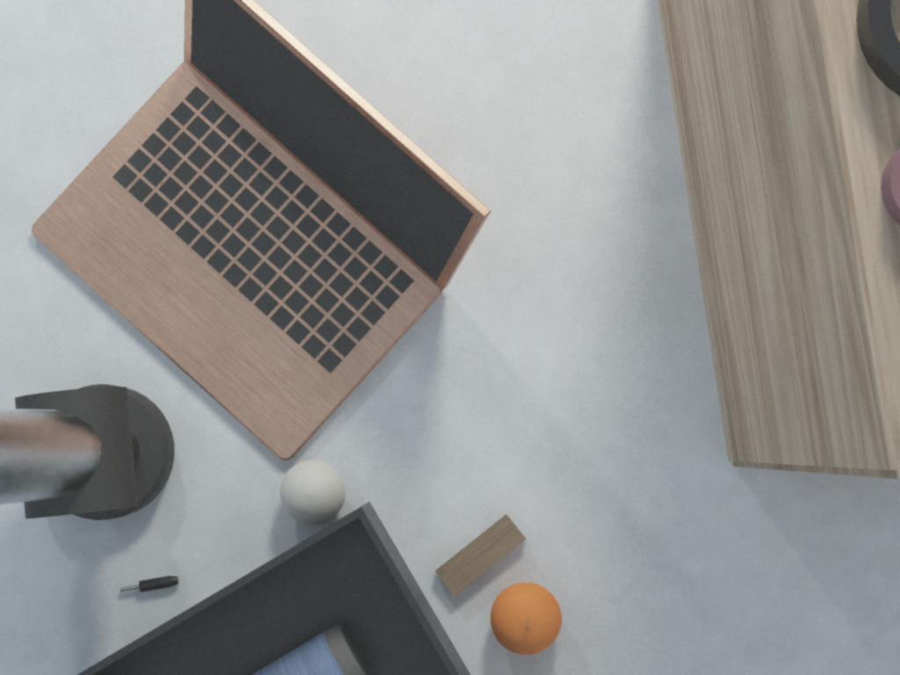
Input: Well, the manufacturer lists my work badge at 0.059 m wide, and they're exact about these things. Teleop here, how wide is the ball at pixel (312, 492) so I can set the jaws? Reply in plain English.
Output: My estimate is 0.05 m.
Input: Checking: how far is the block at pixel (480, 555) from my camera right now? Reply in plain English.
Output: 1.3 m from the camera.
